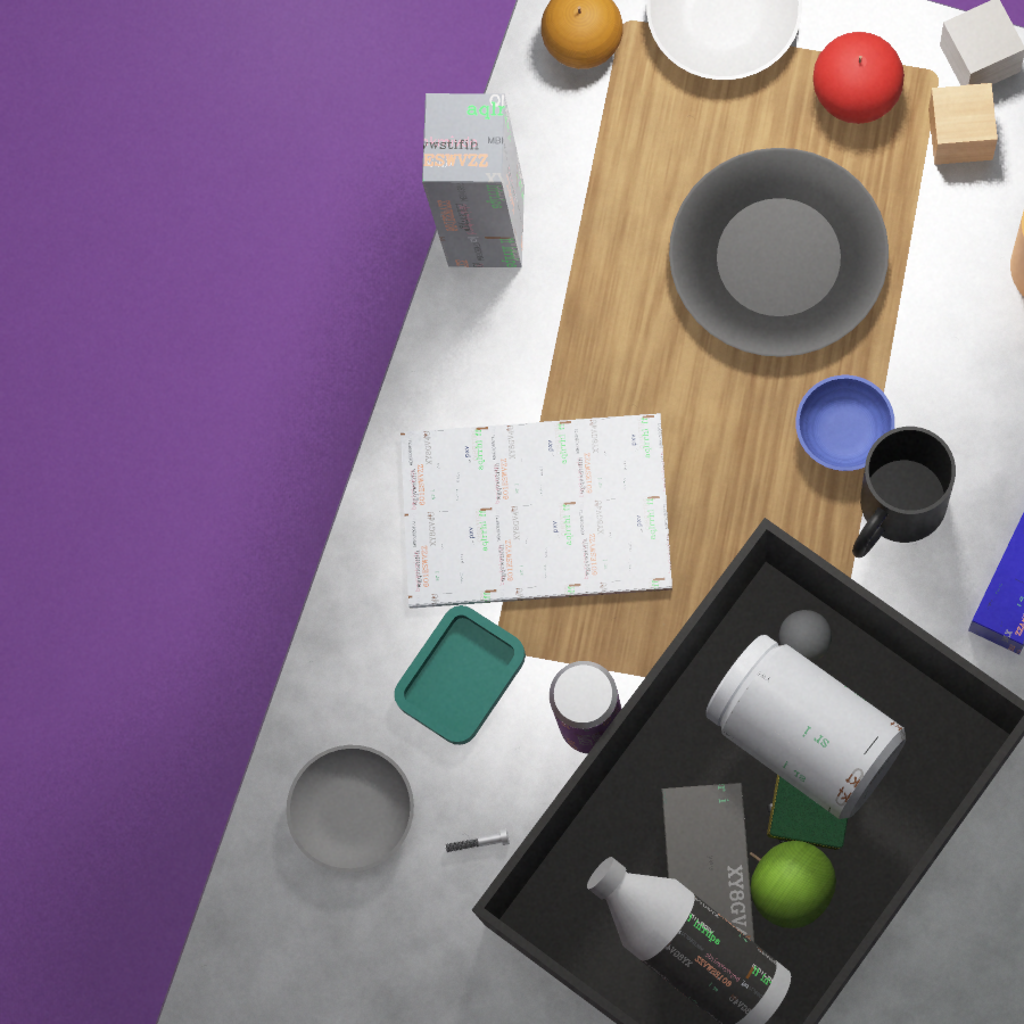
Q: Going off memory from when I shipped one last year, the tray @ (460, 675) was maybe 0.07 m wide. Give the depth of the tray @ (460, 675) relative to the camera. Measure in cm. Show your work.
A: True span ≈ 7.7 cm
Endpoints: (421, 648), (498, 700)
Span in pixels = √((498 − 421)² + (700 − 648)²) = 93 px
Focal length ≈ 2990 px
Depth = focal length × true span ÷ span in pixels = 2990 × 7.7 ÷ 93 = 247.6 cm
